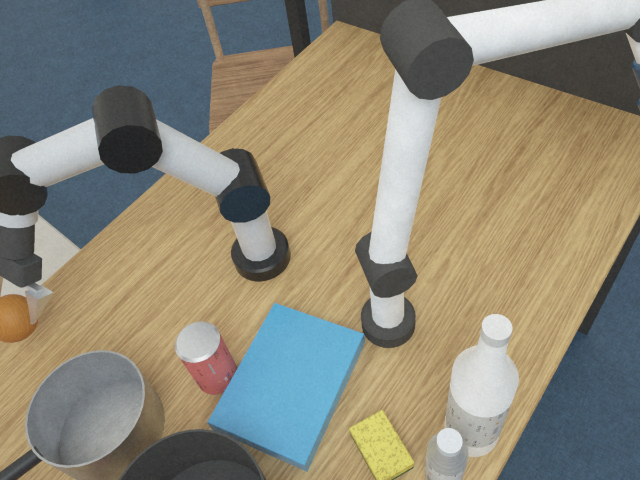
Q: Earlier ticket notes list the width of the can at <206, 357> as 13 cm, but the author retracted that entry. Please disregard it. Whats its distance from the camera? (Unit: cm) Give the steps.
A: Physical size ≈ 6.4 cm
Edge pixels: (187, 370), (226, 345)
Apparent size = √((226 − 187)² + (370 − 345)²) = 46 px
Focal length ≈ 590 px
Distance from the camera = focal length × physical size / apparent size = 590 × 6.4 / 46 = 82.1 cm
